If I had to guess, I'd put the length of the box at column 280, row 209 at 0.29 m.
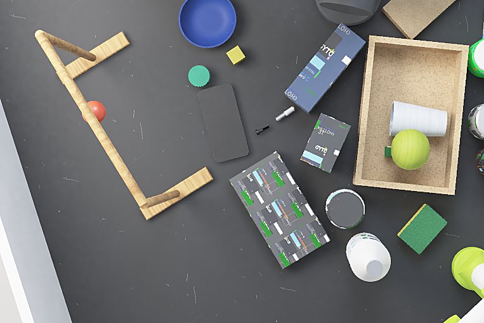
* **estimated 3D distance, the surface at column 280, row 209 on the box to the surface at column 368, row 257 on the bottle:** 0.28 m
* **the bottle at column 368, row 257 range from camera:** 1.78 m
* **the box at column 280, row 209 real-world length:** 0.21 m
